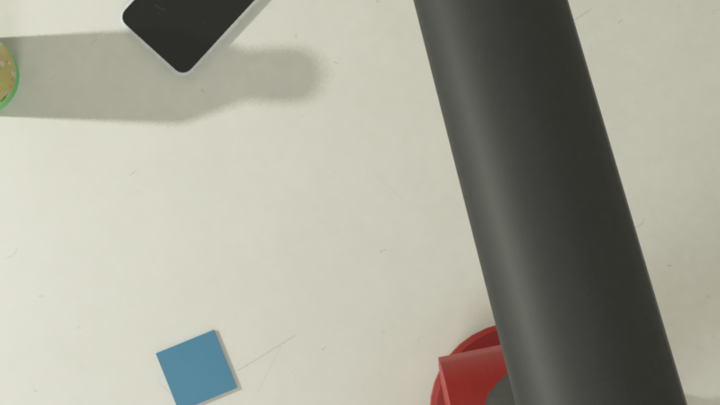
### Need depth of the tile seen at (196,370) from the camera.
Around 58.3 in.

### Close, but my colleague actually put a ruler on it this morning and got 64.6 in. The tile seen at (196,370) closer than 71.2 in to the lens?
Yep

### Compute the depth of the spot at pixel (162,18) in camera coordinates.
It's 65.3 in away.

